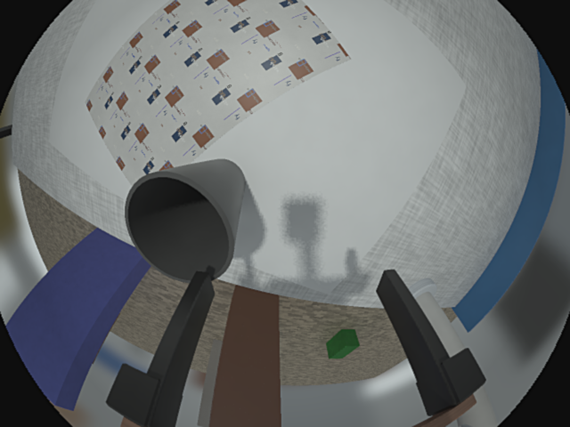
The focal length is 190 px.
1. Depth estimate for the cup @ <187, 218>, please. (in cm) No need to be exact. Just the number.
16
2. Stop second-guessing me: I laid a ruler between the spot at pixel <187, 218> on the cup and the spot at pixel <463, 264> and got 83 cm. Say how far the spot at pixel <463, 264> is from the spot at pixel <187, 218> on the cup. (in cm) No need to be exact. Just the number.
83
